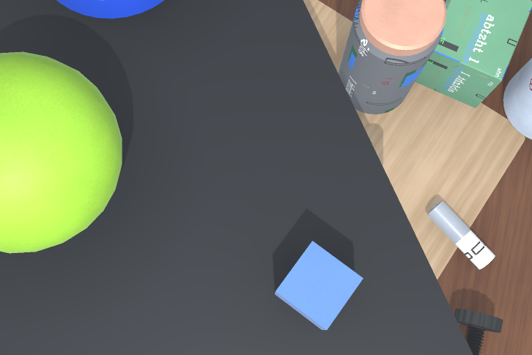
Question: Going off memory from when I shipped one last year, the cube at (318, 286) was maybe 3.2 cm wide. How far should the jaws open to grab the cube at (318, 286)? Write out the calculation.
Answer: Depth ≈ 25.5 cm
Edge pixels: (293, 267), (344, 305)
Apparent size = √((344 - 293)² + (305 - 267)²) = 64 px
Focal length ≈ 660 px
Real size = depth × apparent size / focal length = 25.5 × 64 / 660 = 2.5 cm
